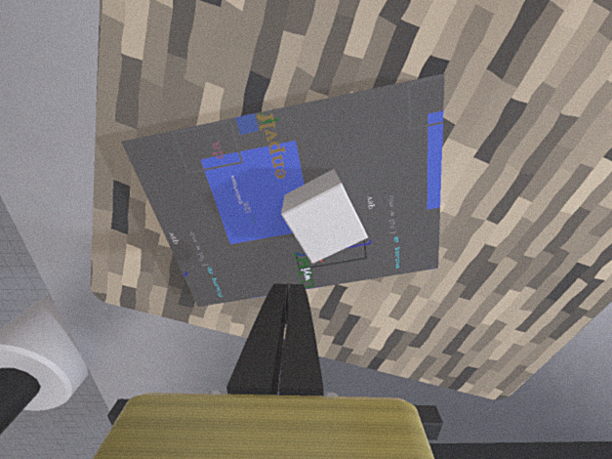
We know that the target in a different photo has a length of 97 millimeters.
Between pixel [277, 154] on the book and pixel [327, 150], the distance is 30 millimeters.
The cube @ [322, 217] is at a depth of 138 millimeters.
